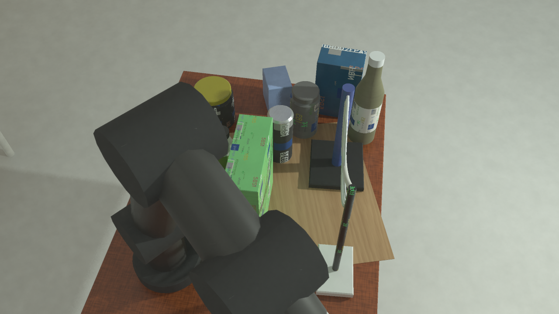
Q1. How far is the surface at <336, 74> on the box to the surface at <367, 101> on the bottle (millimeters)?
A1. 104 millimetres

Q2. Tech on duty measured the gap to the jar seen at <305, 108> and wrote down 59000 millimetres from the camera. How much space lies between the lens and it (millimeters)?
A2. 59000 millimetres can't be right. It looks like about 1040 millimetres.

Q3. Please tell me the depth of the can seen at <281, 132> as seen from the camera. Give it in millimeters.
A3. 996 millimetres

